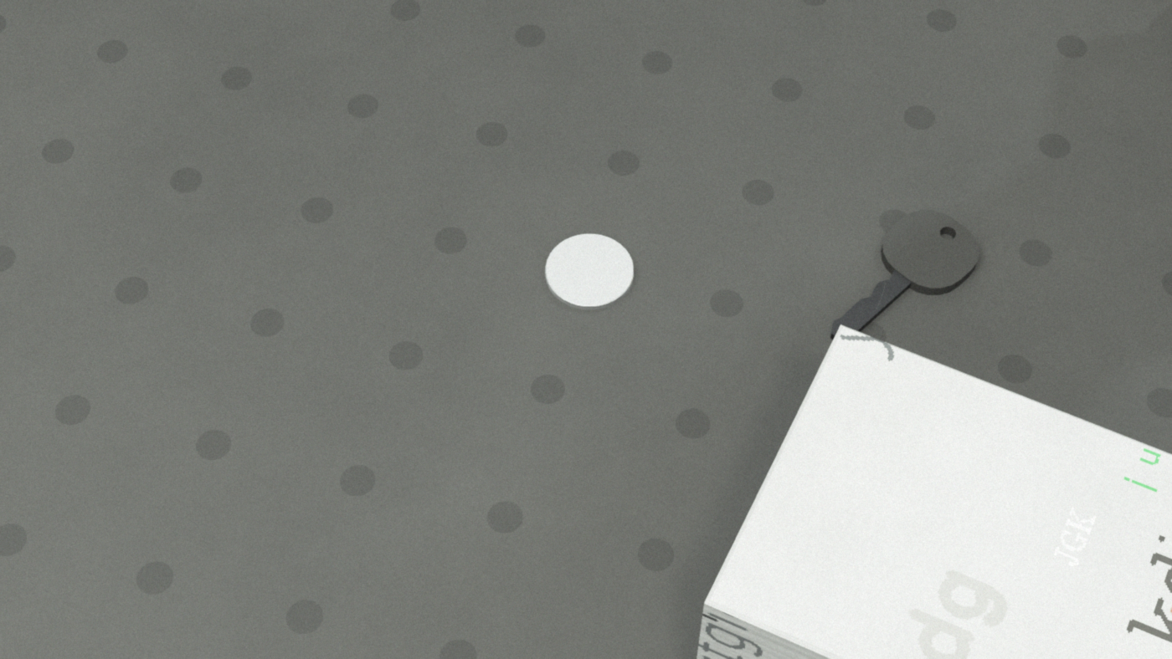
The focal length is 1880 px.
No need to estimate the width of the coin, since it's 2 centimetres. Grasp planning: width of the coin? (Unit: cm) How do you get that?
True span ~ 2.0 cm, as given
No estimate is needed, so the answer is 2.0 cm.
